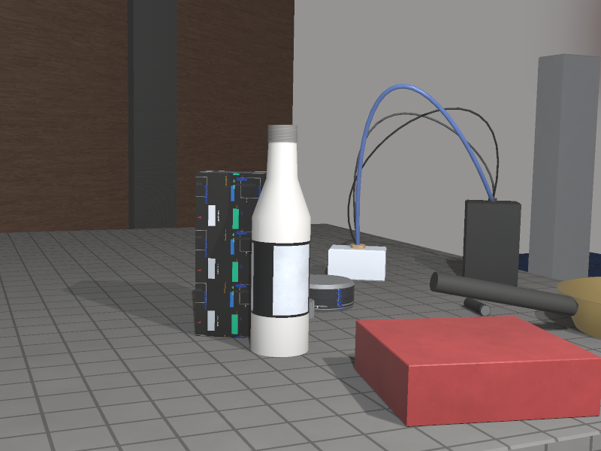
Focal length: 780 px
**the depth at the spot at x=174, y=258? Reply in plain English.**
The distance from the camera to the spot at x=174, y=258 is 1423 mm.

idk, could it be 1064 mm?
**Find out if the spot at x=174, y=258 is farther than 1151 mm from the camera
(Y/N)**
Y.

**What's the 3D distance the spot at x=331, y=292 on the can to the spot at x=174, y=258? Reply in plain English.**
The 3D distance between the spot at x=331, y=292 on the can and the spot at x=174, y=258 comes to 509 mm.

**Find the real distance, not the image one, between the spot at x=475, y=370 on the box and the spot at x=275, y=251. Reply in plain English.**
Measured in 3D, the distance from the spot at x=475, y=370 on the box to the spot at x=275, y=251 is 249 mm.

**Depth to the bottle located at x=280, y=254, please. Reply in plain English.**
In camera coordinates, the bottle located at x=280, y=254 has a depth of 774 mm.

